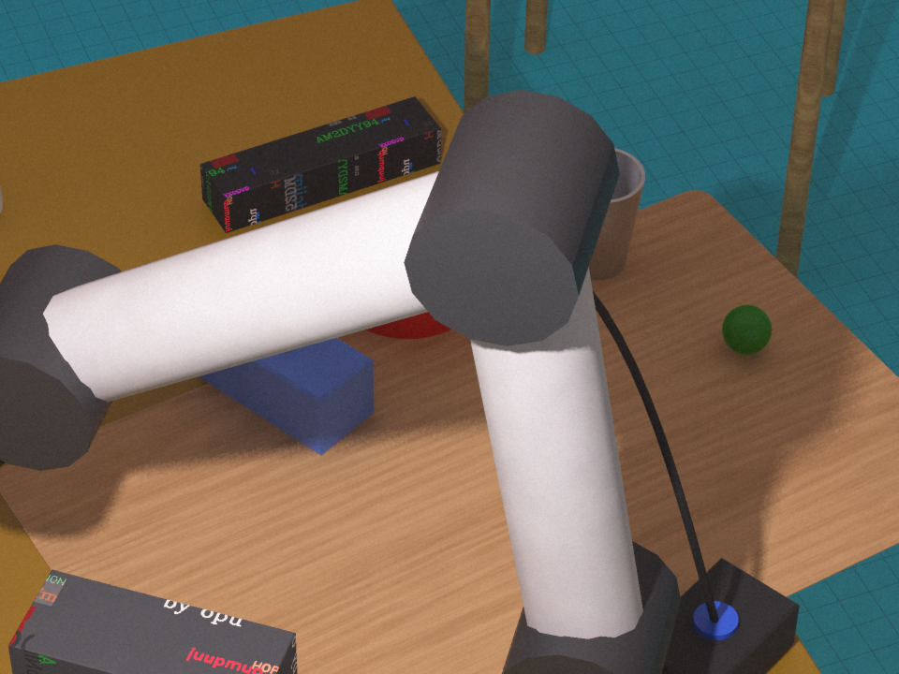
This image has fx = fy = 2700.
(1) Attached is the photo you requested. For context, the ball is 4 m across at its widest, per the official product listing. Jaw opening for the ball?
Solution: I think there's been a mix-up: it looks like 4cm, not 4 m.
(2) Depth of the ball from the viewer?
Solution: Approximately 200cm.
